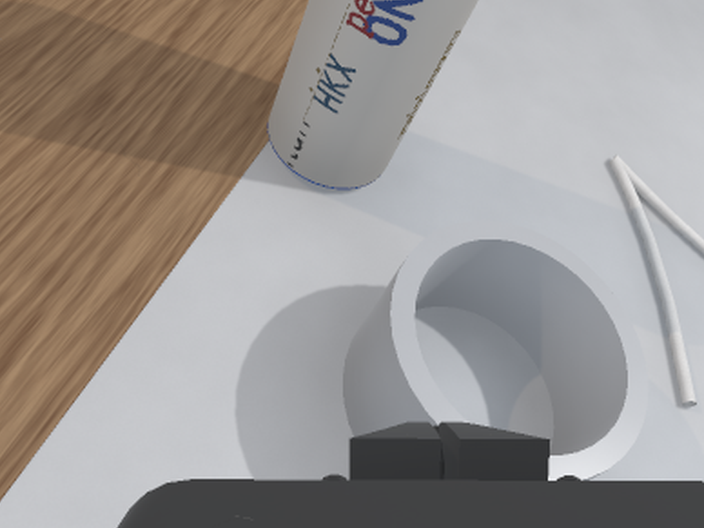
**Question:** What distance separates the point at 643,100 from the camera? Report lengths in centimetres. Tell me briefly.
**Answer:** Estimated at 42 centimetres.

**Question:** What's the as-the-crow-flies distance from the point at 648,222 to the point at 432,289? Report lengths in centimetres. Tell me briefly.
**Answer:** Roughly 14.7 centimetres.

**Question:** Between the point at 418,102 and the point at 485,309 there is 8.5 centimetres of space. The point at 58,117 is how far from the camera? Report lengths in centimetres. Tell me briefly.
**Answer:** That's 28.9 centimetres.

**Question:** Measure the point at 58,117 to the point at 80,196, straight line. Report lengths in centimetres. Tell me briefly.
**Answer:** Straight line: 3.7 centimetres.

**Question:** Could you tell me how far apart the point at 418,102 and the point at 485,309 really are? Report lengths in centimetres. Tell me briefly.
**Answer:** It comes to 8.5 centimetres.

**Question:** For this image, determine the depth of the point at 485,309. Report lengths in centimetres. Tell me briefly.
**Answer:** The depth is 29.7 centimetres.

